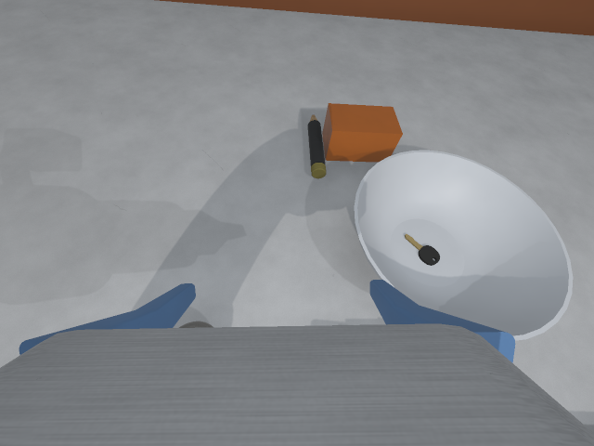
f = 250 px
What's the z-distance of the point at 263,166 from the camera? 0.31 meters
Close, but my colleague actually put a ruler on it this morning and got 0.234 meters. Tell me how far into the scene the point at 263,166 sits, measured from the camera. 0.234 meters
